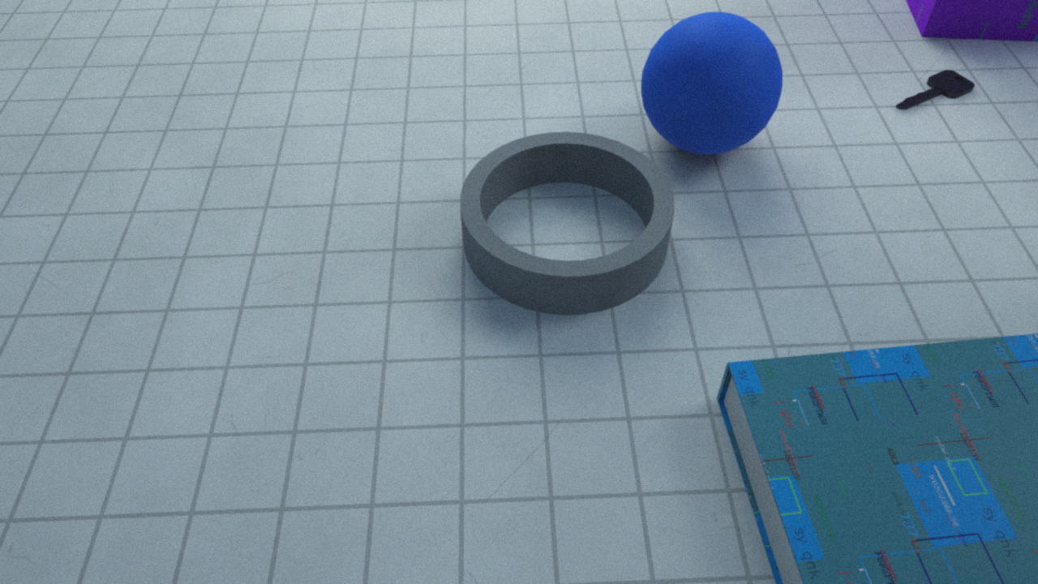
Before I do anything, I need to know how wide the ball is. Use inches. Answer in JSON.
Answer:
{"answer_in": 2.5}
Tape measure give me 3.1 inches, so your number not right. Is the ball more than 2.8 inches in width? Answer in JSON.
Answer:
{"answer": true}
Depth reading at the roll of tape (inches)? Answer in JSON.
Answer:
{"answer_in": 15.9}
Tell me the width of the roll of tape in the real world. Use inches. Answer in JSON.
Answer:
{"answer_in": 4.3}
